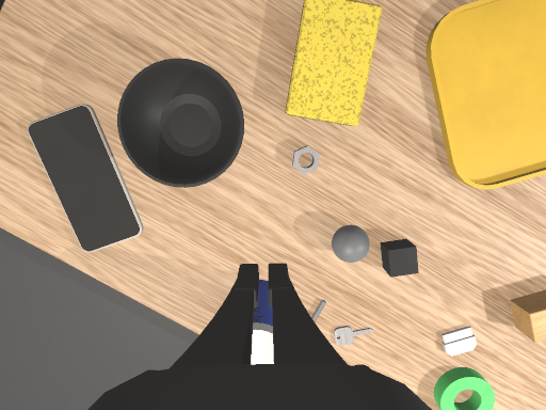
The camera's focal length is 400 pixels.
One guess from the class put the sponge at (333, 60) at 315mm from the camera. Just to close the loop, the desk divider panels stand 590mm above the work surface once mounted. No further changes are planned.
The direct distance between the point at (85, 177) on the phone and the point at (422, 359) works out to 433mm.
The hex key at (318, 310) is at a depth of 449mm.
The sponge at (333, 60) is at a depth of 380mm.
